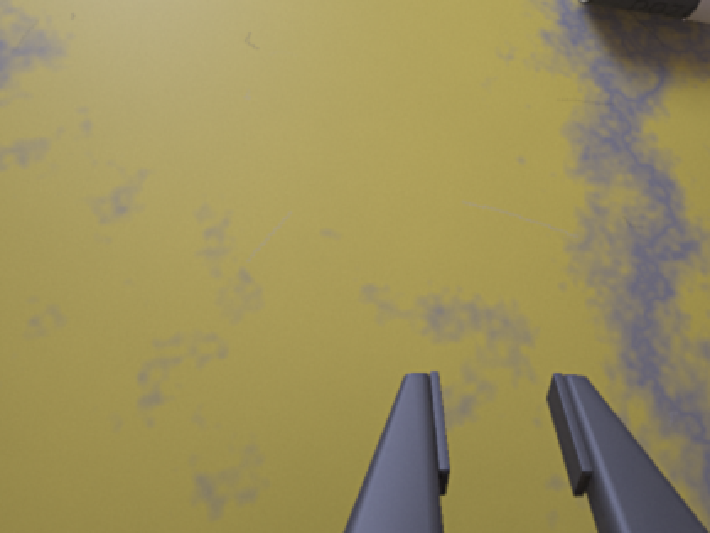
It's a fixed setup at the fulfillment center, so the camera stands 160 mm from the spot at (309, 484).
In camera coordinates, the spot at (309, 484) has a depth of 160 mm.
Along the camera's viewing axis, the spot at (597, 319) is 190 mm out.
